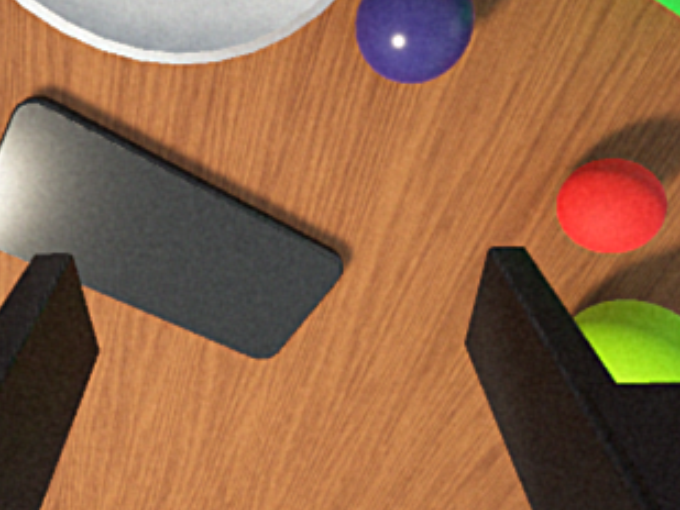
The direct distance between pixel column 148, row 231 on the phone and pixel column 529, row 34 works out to 17.5 cm.
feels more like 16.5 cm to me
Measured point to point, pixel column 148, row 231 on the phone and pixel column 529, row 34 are 17.5 cm apart.
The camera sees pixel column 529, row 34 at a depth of 20.3 cm.
